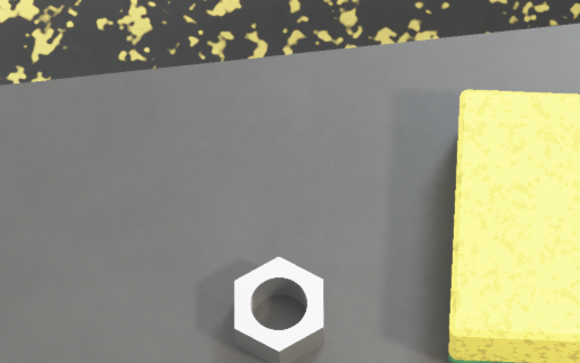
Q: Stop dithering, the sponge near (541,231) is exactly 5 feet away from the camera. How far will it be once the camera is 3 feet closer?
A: 2 feet
